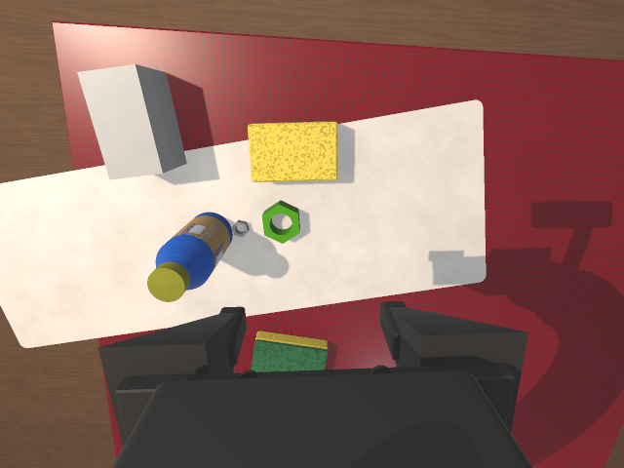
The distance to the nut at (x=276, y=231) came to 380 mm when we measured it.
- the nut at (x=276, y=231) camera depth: 380 mm
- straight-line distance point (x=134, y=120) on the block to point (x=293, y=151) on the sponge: 135 mm
